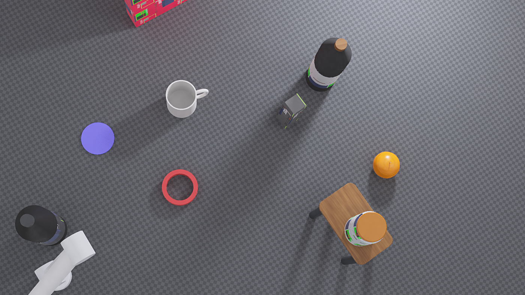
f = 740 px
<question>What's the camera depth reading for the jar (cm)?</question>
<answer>179</answer>
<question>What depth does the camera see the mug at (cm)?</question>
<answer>213</answer>
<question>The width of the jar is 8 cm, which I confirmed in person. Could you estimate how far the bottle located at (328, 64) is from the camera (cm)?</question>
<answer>204</answer>
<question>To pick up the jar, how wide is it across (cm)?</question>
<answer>8</answer>
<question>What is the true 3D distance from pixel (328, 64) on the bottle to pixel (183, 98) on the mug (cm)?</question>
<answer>47</answer>
